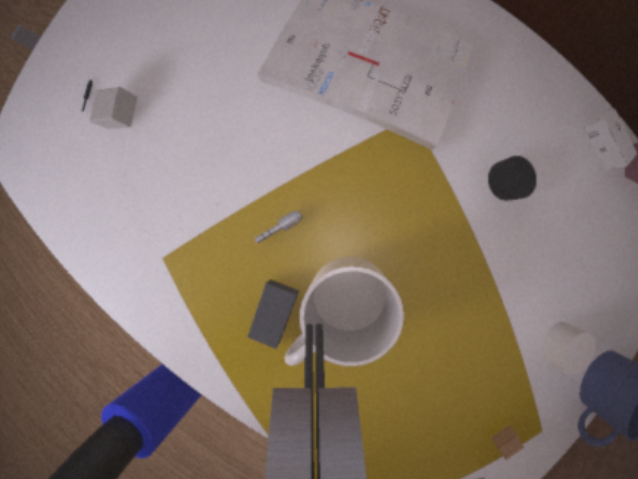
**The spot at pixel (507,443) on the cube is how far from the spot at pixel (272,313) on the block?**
0.313 m.

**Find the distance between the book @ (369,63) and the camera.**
0.283 m.

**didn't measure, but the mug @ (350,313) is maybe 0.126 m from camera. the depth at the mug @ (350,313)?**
0.307 m.

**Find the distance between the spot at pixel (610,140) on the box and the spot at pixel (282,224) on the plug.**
0.384 m.

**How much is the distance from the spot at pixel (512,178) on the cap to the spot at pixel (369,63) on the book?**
0.177 m.

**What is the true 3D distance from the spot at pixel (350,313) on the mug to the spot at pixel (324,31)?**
0.289 m.

